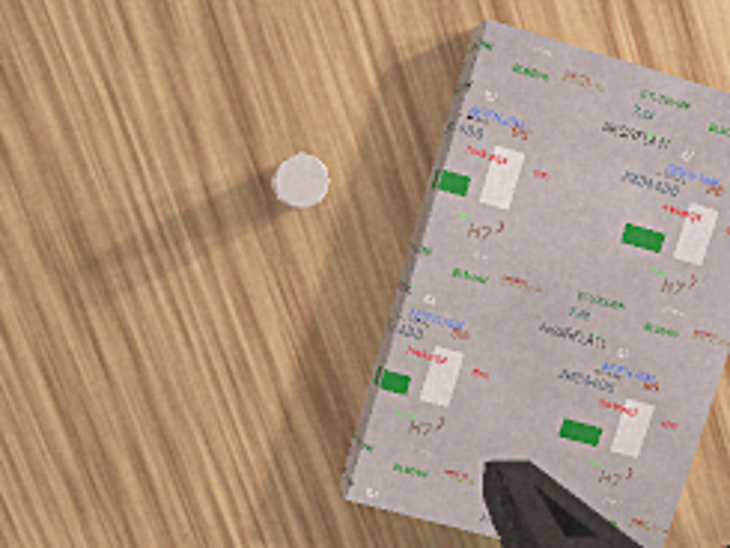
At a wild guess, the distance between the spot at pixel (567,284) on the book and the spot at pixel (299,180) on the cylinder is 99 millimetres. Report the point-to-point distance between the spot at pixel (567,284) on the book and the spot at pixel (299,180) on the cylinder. It comes to 128 millimetres.
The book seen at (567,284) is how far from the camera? Depth: 401 millimetres.
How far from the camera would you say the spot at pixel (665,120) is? Close to 401 millimetres.
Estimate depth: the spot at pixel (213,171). That's 398 millimetres.
